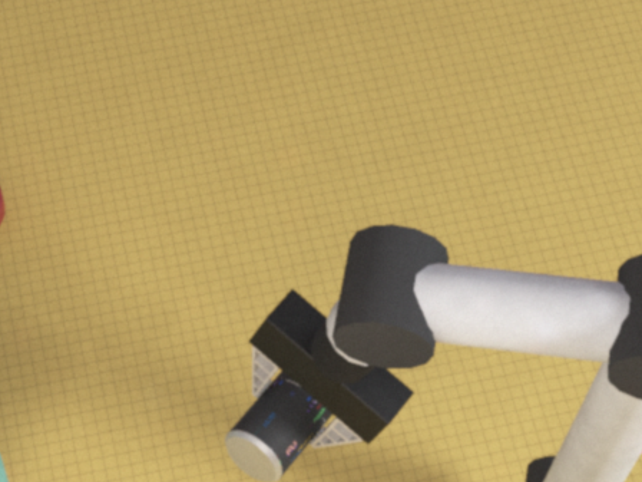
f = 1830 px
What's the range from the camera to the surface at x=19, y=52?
approximately 2.3 meters

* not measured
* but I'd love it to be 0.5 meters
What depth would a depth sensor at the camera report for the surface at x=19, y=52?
approximately 2.3 meters

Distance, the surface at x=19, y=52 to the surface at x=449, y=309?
approximately 1 meter

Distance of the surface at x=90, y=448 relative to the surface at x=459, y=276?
approximately 0.7 meters

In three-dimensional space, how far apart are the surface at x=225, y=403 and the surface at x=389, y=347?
approximately 0.6 meters

